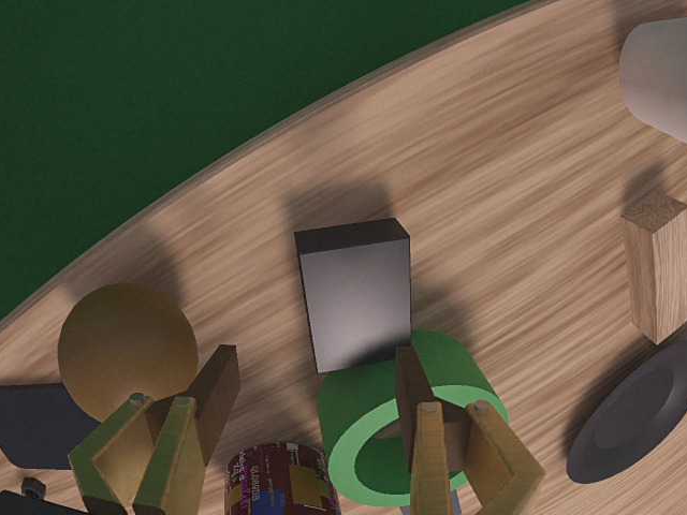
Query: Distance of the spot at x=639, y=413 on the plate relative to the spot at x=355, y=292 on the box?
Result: Around 33.9 cm.
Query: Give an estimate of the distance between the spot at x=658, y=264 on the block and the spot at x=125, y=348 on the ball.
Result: Around 28.6 cm.
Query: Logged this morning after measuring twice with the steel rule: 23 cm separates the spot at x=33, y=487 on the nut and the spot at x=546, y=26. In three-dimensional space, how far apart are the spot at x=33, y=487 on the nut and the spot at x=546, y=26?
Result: 23 cm.
